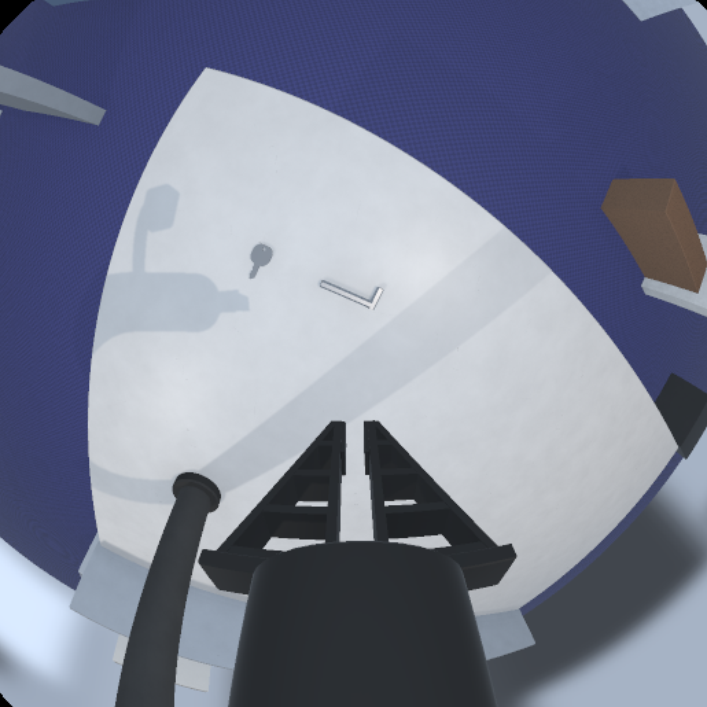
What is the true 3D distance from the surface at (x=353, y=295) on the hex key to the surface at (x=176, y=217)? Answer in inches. I'd say 9.8 inches.
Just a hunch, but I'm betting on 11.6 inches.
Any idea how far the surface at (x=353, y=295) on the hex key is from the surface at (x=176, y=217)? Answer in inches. I'd say 9.8 inches.
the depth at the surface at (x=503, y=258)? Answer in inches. Approximately 14.7 inches.
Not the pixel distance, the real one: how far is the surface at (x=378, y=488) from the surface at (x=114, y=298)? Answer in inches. Somewhere around 17.1 inches.
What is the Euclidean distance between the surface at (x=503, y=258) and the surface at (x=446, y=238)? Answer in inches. 3.5 inches or so.
